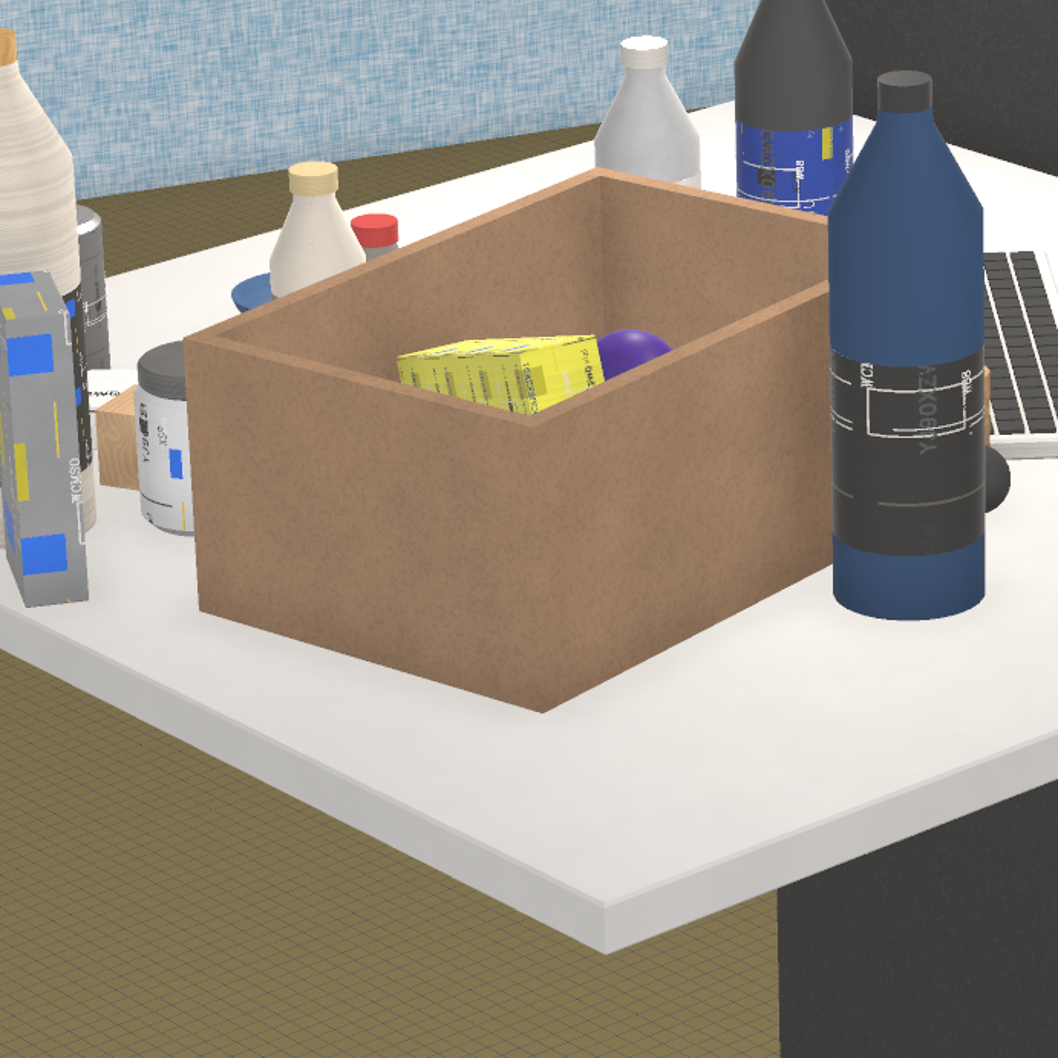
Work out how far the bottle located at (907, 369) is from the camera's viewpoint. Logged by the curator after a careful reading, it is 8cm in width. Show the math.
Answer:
Actual size = 8.0 cm (given)
Opposite edges: (830, 345), (983, 344)
Apparent size = sqrt((983 - 830)^2 + (345 - 344)^2) = 153 px
Focal length: about 5430 px
Distance from the camera = focal length * actual size / apparent size = 5430 * 8.0 / 153 = 283.9 cm
